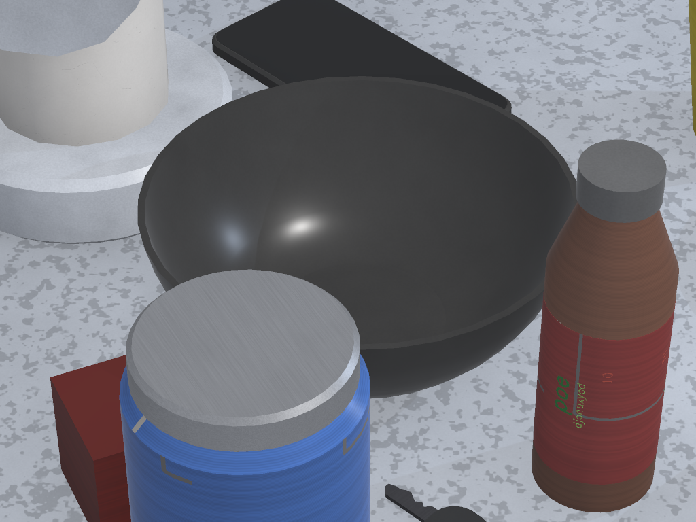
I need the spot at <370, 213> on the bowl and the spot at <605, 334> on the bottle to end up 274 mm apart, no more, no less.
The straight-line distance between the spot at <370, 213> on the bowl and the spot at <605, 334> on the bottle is 197 mm.
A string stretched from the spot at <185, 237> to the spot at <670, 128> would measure 251 mm.
